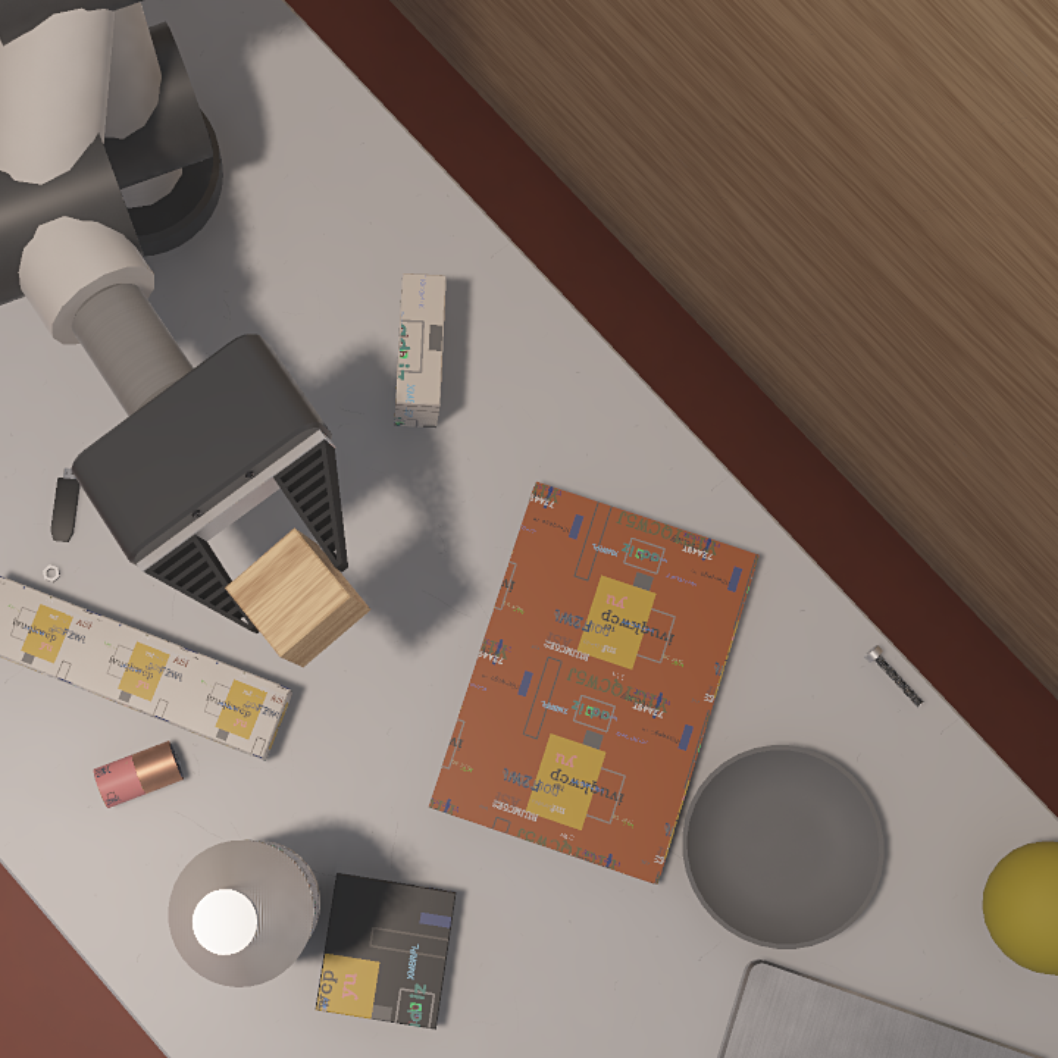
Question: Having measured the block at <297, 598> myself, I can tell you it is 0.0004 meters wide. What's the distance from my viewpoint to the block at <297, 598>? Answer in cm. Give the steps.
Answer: 0.0004 meters can't be right, so I'll go by the picture.
Real size ≈ 4.9 cm
Opposite edges: (260, 631), (333, 568)
Apparent size = √((333 − 260)² + (631 − 568)²) = 96 px
Focal length ≈ 1950 px
Depth = focal length × real size ÷ apparent size = 1950 × 4.9 ÷ 96 = 99.5 cm
